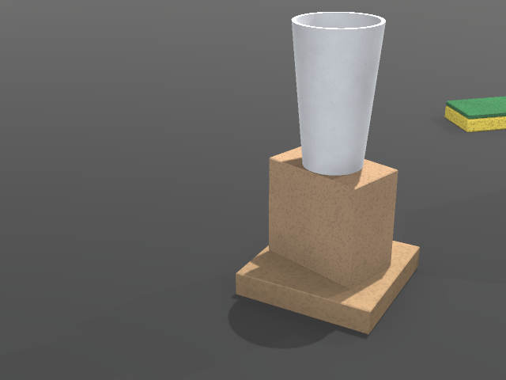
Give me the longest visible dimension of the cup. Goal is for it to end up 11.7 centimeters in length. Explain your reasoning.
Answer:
Distance ~ 53.5 cm
Opposite edges: (338, 12), (338, 175)
Apparent size = 175 - 12 = 163 px
Focal length ~ 720 px
Actual size = distance * apparent size / focal length = 53.5 * 163 / 720 = 12.1 cm
